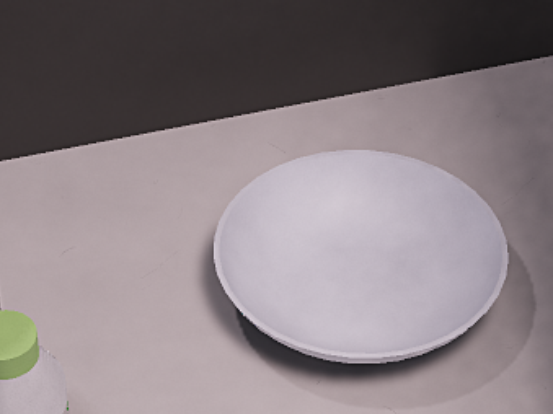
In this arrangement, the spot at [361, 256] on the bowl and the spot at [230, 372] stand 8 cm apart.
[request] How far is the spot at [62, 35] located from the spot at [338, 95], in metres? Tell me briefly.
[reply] 0.136 m
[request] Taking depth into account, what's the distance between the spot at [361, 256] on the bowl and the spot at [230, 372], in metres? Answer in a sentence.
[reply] I get 0.08 m.
